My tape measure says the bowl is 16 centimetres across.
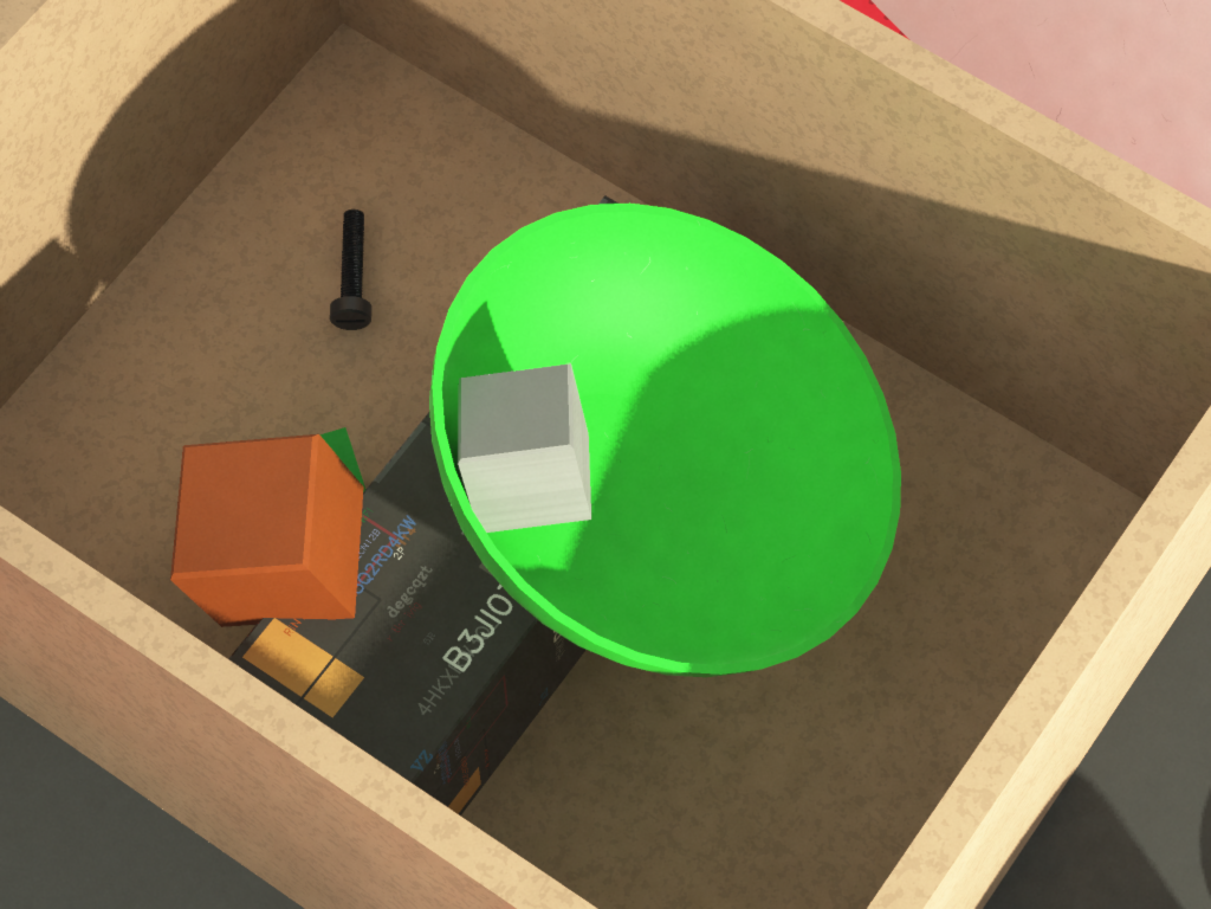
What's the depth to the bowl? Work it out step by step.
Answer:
Actual span ≈ 16.0 cm (your figure)
Endpoints: (469, 274), (857, 613)
Span in pixels = √((857 − 469)² + (613 − 274)²) = 515 px
Focal length ≈ 2920 px
Depth = focal length × actual span / span in pixels = 2920 × 16.0 / 515 = 90.7 cm
